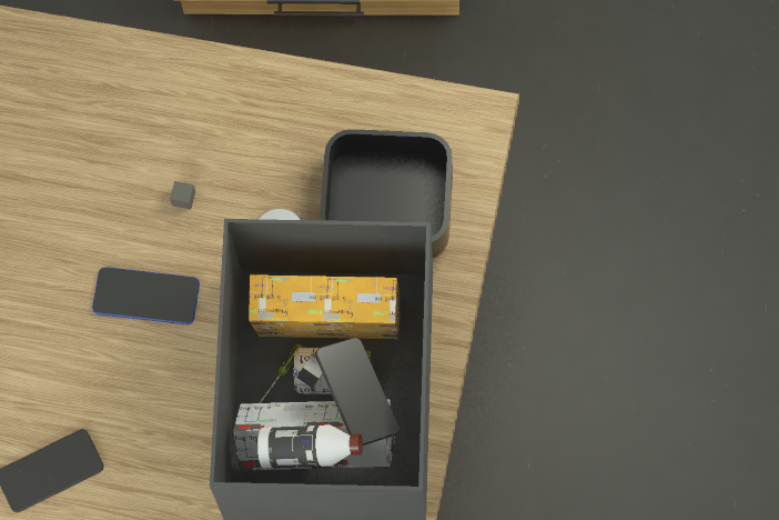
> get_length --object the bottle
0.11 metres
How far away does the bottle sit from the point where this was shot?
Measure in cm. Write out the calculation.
Actual size ≈ 11.0 cm (your figure)
Edge pixels: (257, 448), (362, 444)
Size in pixels = √((362 − 257)² + (448 − 444)²) = 105 px
Focal length ≈ 2490 px
Distance from the camera = focal length × actual size / size in pixels = 2490 × 11.0 / 105 = 260.9 cm
